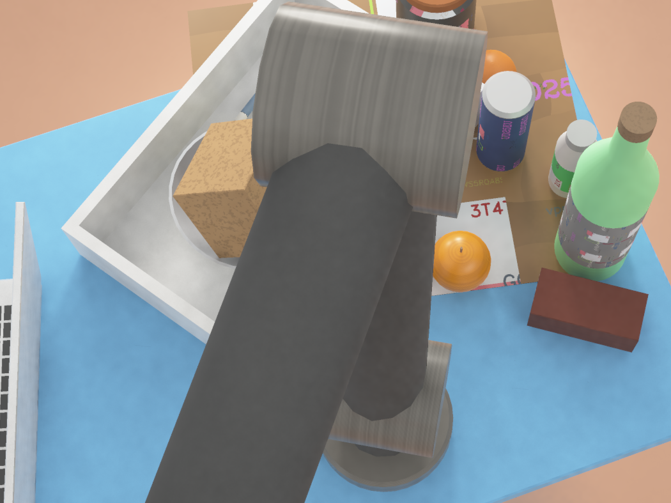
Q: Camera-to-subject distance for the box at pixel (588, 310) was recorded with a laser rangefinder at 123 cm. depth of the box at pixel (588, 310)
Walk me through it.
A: Depth: about 123.0 cm (given)
Answer: 123.0 cm
